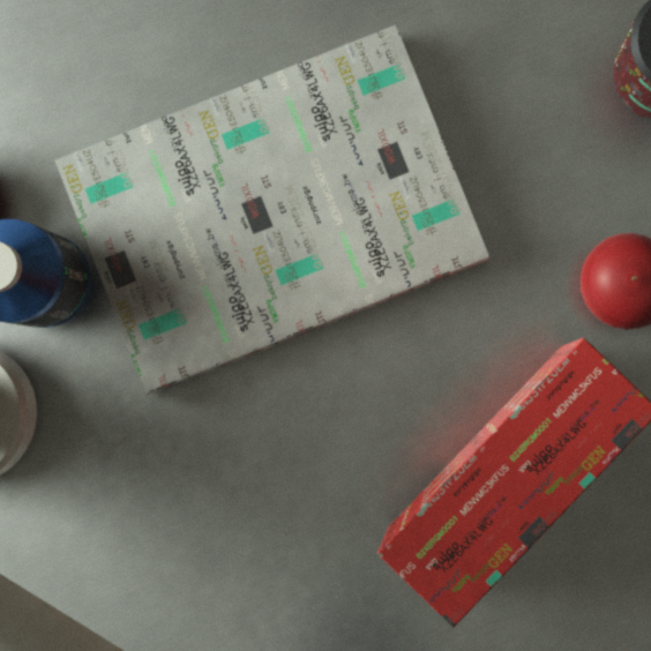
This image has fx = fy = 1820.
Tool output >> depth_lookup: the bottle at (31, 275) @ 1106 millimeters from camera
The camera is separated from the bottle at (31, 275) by 1106 millimeters.
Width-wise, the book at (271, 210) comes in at 167 millimeters.
